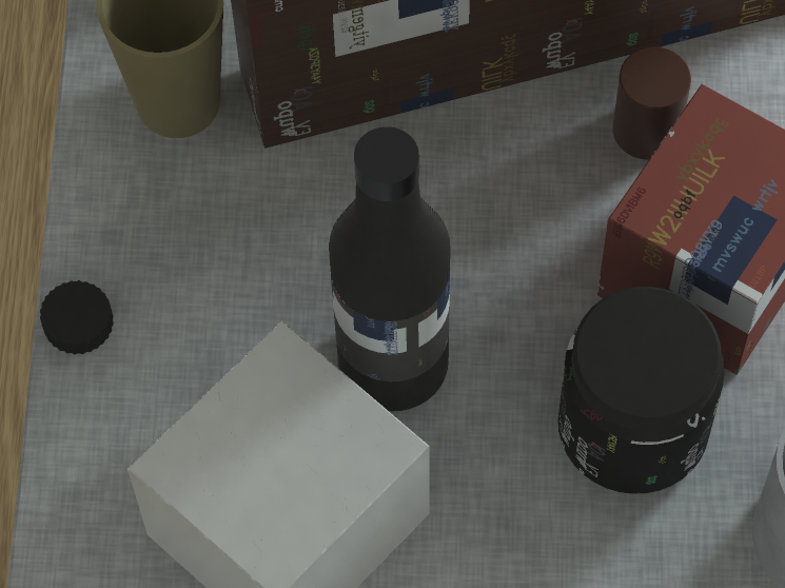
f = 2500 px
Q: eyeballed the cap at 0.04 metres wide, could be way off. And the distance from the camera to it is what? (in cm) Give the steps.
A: True span ≈ 3.8 cm
Edges: (42, 326), (110, 308)
Apparent span = sqrt((110 - 42)^2 + (326 - 308)^2) = 70 px
Distance from the camera = focal length * true span / apparent span = 2500 * 3.8 / 70 = 135.7 cm
